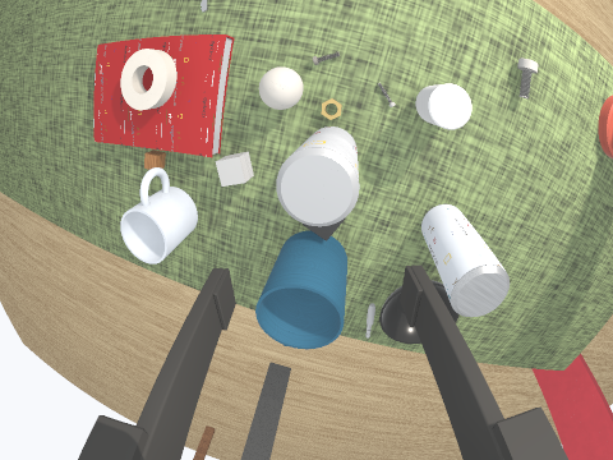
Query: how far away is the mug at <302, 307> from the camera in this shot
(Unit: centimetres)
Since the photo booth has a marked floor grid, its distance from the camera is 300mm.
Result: 30 cm
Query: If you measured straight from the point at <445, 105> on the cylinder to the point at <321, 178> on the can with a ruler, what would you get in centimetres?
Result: 11.9 cm
